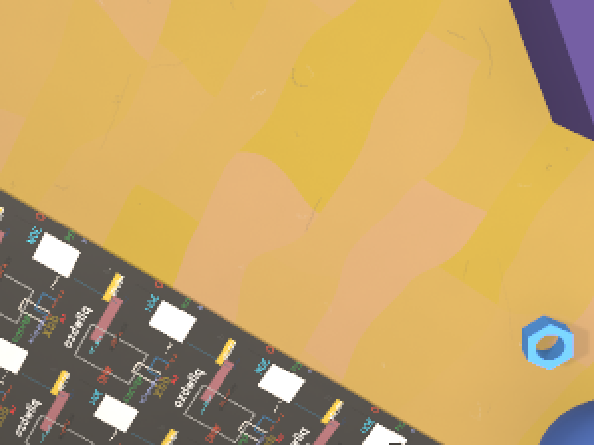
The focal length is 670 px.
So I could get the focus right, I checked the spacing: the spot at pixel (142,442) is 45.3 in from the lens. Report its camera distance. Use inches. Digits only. 45.3
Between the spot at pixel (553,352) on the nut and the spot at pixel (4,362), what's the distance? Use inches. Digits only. 40.5
